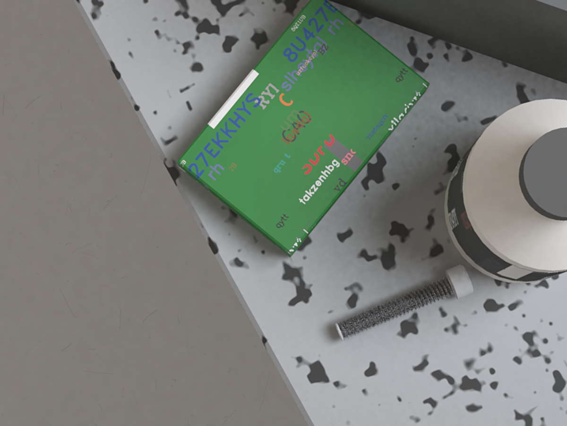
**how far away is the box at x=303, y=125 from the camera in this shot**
approx. 746 millimetres

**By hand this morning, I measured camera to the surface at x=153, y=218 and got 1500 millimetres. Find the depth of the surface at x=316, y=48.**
approx. 743 millimetres

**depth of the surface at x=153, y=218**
1500 millimetres

